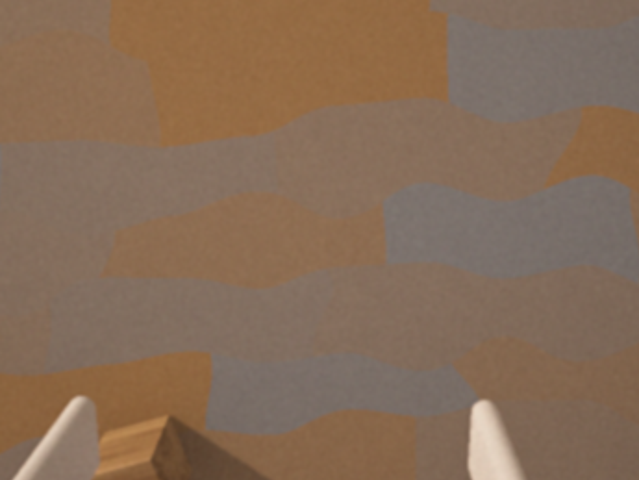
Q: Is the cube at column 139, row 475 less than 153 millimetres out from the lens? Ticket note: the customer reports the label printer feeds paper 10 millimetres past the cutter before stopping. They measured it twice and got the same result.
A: No
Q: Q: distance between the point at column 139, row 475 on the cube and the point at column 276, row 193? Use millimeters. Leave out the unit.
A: 104
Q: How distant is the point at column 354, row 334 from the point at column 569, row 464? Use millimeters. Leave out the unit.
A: 100
